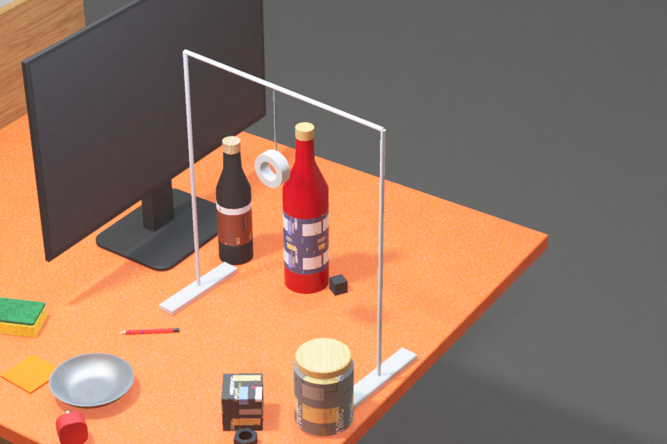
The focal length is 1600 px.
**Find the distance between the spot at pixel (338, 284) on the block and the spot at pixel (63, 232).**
0.46m

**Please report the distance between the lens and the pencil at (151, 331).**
2.59m

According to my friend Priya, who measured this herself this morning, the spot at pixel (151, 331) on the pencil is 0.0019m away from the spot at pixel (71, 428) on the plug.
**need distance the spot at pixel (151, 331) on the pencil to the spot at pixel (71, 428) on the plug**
I think there's been a mix-up: it looks like 0.29m, not 0.0019m.

